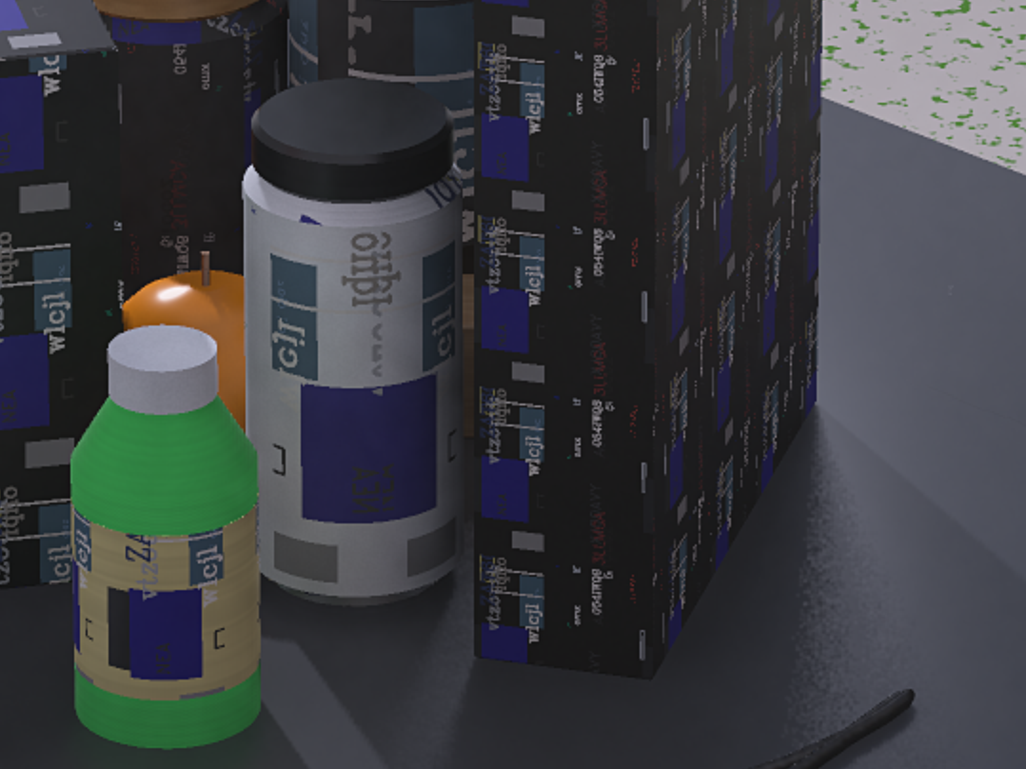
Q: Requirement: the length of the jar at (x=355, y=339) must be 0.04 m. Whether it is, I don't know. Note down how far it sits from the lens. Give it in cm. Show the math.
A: Physical size ~ 14.9 cm
Opposite edges: (353, 78), (353, 604)
Size in pixels = 604 - 78 = 526 px
Focal length ~ 9770 px
Distance from the camera = focal length * physical size / size in pixels = 9770 * 14.9 / 526 = 276.8 cm
